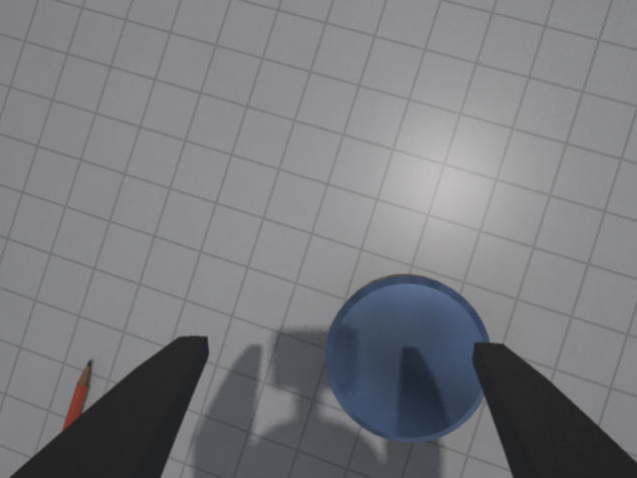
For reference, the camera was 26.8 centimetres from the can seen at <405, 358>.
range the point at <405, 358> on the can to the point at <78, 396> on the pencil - 22.1 centimetres
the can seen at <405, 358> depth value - 26.8 centimetres
